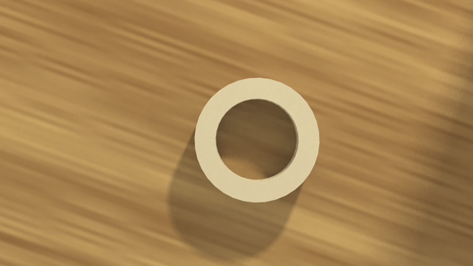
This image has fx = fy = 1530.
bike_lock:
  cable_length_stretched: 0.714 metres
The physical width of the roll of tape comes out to 0.048 metres.
